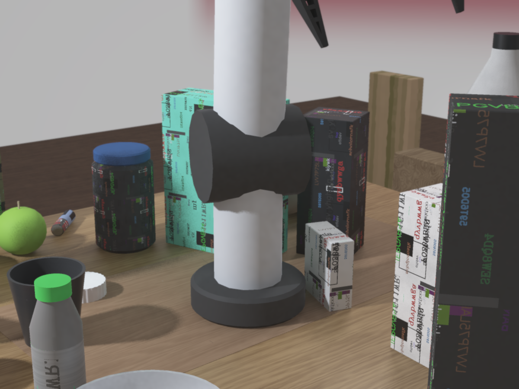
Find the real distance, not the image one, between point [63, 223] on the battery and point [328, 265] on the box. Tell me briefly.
I'd say 0.441 metres.

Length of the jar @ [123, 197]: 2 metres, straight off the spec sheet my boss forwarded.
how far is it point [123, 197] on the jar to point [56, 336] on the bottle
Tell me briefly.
About 0.416 metres apart.

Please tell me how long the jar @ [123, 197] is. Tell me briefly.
About 0.152 metres, going by the photo. Is 2 metres a typo?

